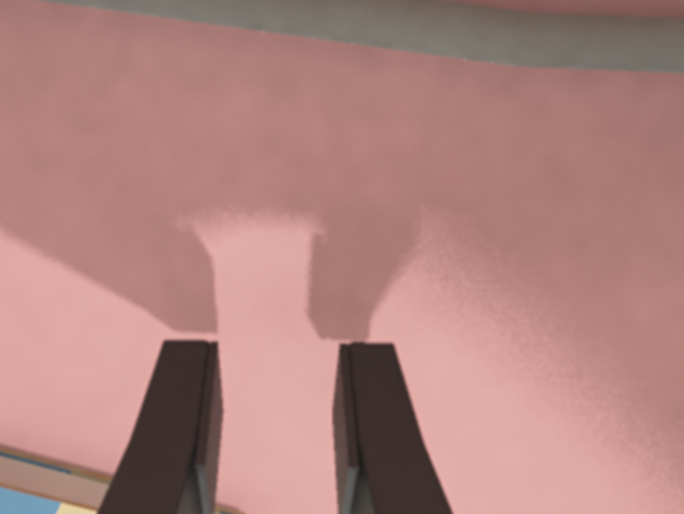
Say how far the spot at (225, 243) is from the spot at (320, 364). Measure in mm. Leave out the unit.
34
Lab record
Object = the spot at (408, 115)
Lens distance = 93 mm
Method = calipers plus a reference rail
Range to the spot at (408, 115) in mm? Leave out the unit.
93
